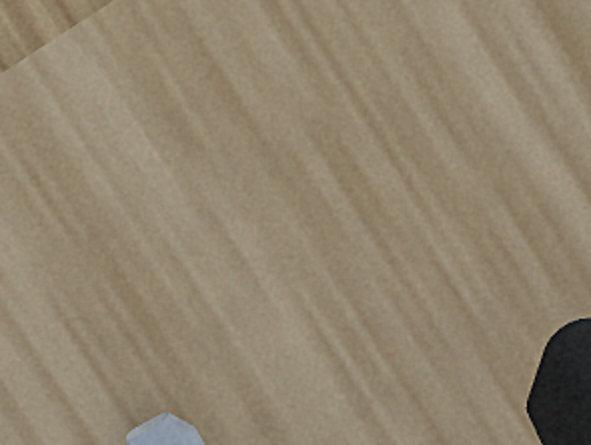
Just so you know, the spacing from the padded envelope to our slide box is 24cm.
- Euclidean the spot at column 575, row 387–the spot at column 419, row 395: 8.6cm
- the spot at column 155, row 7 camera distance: 18.2cm
